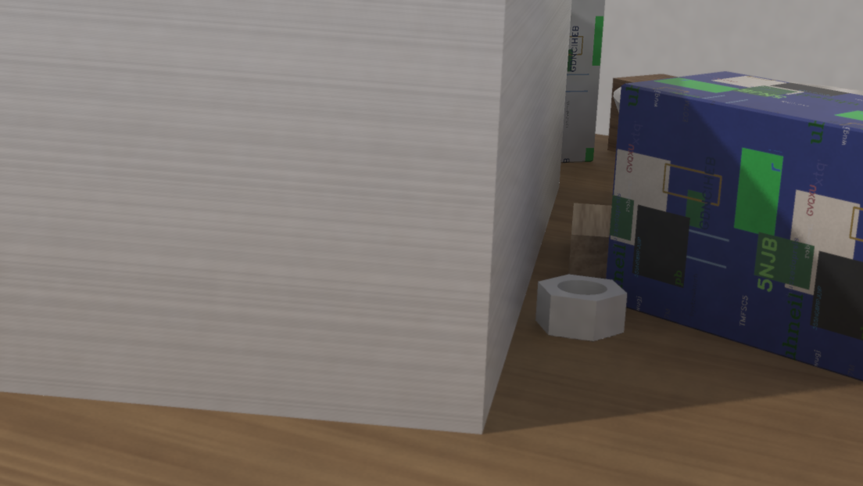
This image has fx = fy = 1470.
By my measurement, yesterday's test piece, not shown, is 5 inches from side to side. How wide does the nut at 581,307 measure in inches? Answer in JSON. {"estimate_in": 1.1}
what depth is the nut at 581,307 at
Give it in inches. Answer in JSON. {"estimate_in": 18.3}
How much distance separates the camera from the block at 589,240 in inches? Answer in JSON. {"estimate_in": 21}
